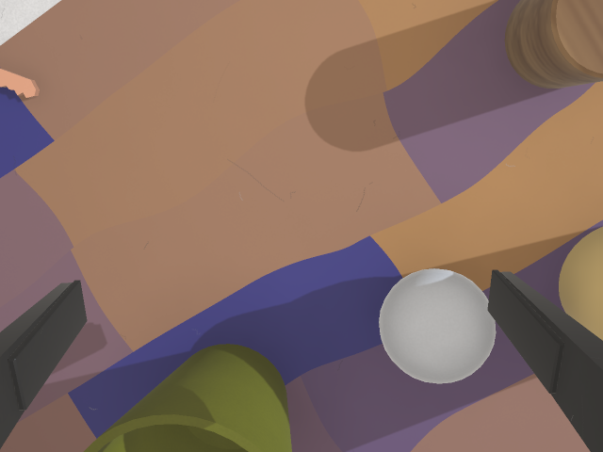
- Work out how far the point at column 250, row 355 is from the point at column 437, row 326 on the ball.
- 81 mm
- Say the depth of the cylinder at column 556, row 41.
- 158 mm
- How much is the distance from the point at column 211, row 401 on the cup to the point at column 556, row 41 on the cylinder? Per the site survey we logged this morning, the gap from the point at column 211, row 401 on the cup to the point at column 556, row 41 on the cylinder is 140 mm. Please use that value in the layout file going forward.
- 140 mm
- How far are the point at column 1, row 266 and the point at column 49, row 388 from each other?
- 55 mm
